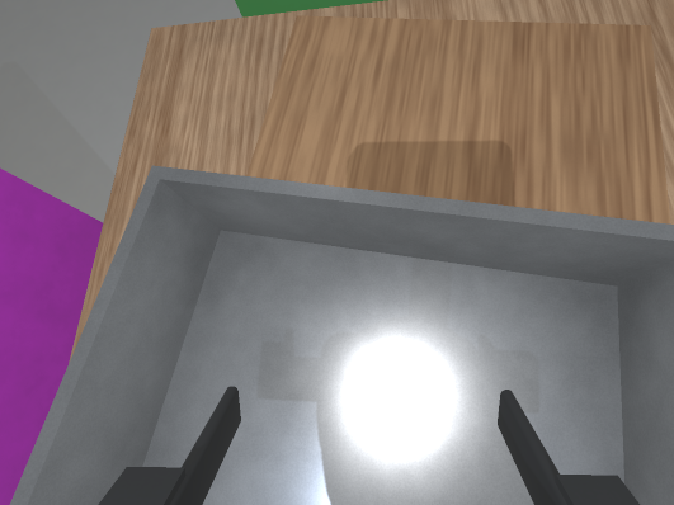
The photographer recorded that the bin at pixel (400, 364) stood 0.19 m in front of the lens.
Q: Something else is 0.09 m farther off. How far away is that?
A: It works out to 0.28 m.
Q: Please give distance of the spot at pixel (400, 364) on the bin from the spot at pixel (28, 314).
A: A straight line from the spot at pixel (400, 364) on the bin to the spot at pixel (28, 314) would be 0.618 m long.
